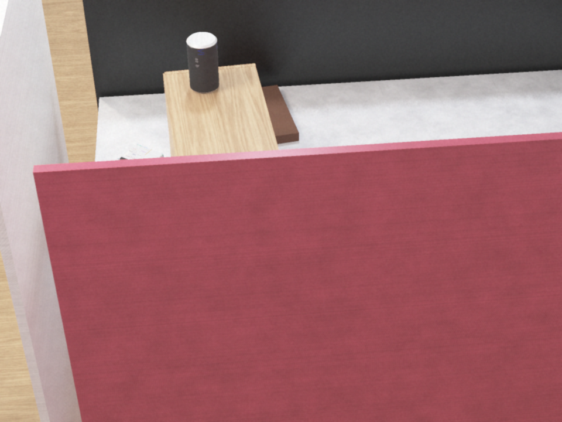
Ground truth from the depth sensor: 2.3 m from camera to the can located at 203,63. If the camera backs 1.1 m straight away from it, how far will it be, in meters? 3.4 m
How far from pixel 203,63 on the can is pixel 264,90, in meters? 0.56 m
